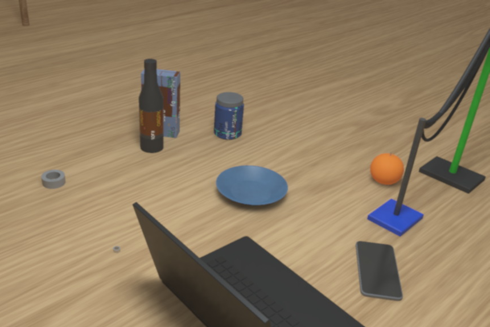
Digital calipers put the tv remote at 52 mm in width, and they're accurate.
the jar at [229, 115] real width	73 mm
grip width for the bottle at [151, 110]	57 mm
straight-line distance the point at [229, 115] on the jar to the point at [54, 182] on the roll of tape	471 mm
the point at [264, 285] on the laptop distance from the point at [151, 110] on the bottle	548 mm
